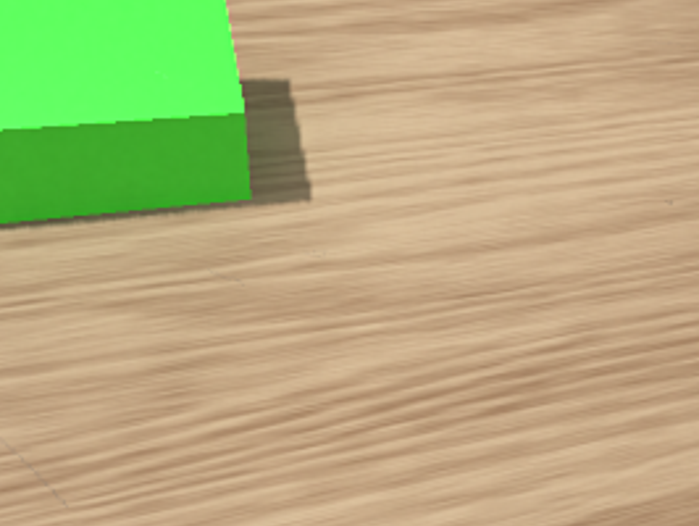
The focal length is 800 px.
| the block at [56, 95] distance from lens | 5.5 inches |
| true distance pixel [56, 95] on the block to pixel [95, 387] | 1.9 inches |
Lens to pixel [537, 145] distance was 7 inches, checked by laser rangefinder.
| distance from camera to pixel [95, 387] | 5.8 inches |
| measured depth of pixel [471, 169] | 6.8 inches |
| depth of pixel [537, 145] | 7 inches |
